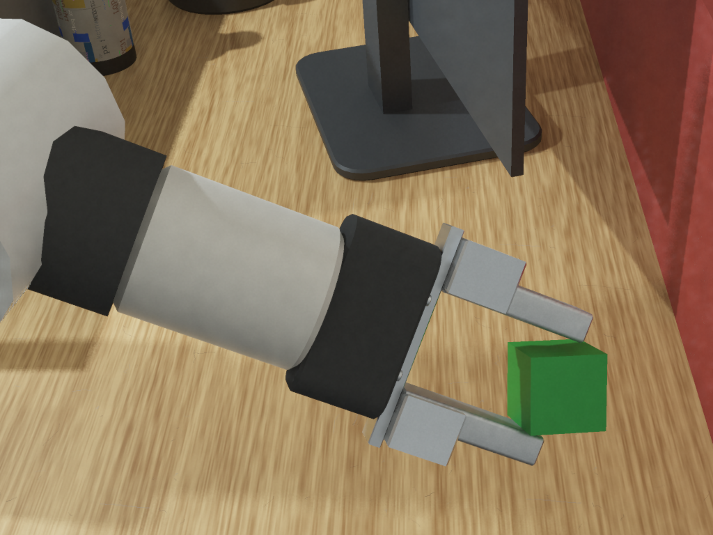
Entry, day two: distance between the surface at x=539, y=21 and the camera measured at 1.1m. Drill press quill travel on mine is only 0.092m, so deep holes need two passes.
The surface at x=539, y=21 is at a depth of 1.1m.
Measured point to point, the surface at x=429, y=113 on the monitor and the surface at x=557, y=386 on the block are 0.491m apart.
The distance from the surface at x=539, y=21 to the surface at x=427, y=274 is 0.694m.
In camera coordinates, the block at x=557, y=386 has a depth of 0.489m.
